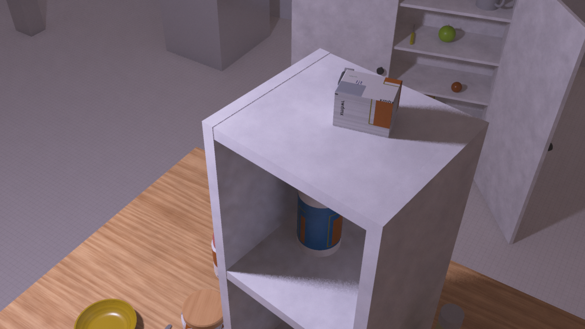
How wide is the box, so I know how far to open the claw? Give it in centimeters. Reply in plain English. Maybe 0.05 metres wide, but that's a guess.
Something like 7 cm.

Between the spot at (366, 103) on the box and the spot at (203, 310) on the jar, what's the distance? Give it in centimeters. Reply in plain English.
Looks like 51.4 cm.

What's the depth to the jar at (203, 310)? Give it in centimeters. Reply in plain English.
It's about 100.3 cm away.

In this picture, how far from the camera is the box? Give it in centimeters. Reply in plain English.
The depth is 65.9 cm.

